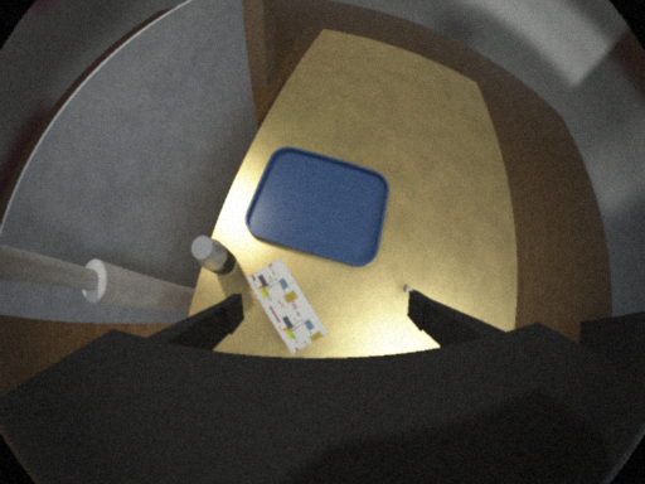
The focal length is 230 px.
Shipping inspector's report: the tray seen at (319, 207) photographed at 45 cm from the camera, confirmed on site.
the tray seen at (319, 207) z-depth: 45 cm
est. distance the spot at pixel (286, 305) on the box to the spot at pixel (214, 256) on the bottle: 13.2 cm
